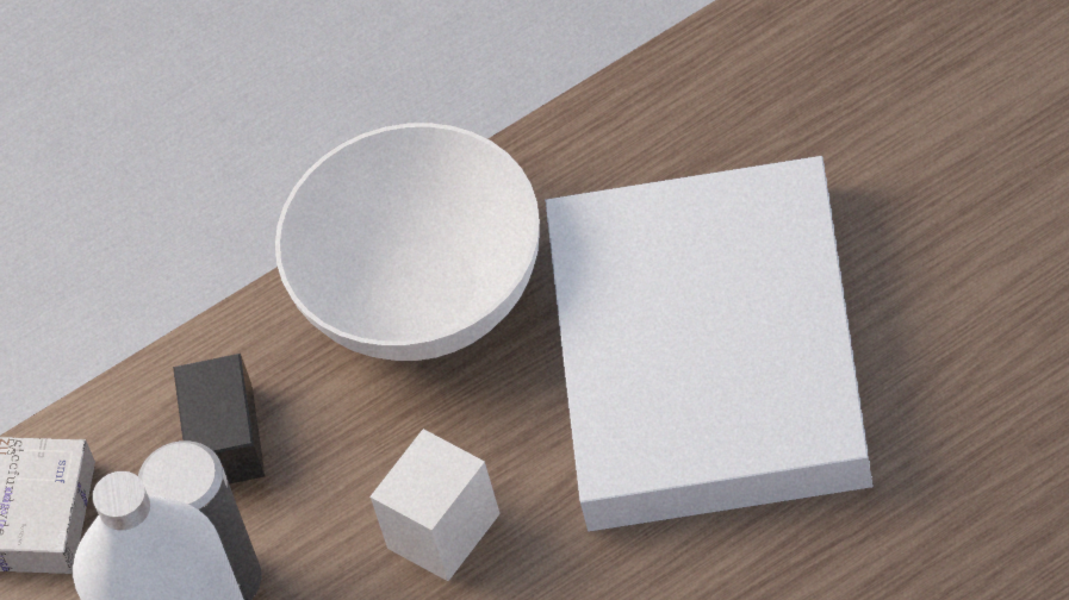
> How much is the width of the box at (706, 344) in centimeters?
18
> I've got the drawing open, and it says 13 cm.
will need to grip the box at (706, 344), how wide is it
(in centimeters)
13
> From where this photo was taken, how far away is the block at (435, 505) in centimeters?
226
